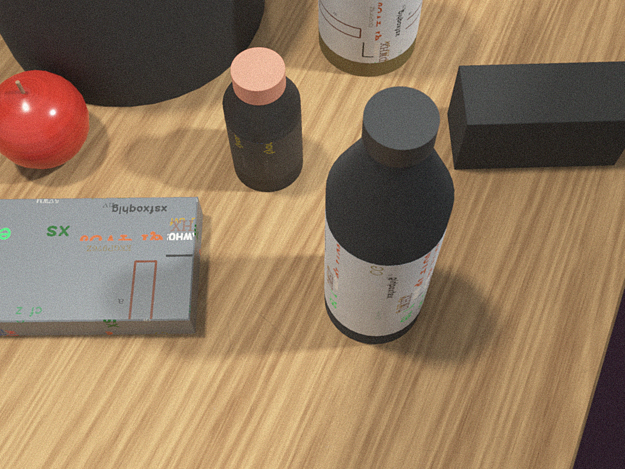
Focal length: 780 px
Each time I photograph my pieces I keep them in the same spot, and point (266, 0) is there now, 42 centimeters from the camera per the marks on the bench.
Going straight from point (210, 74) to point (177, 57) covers 2.8 centimeters.
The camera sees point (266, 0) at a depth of 42 centimeters.
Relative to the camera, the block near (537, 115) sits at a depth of 33.9 centimeters.
